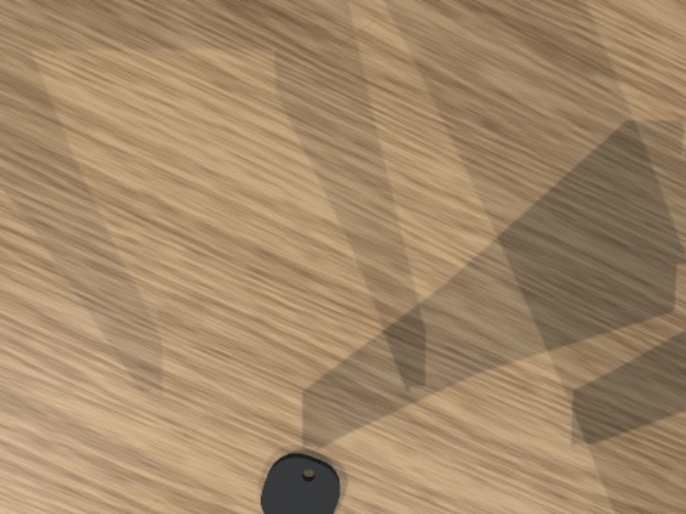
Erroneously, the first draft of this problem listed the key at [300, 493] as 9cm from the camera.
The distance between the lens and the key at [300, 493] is 17cm.
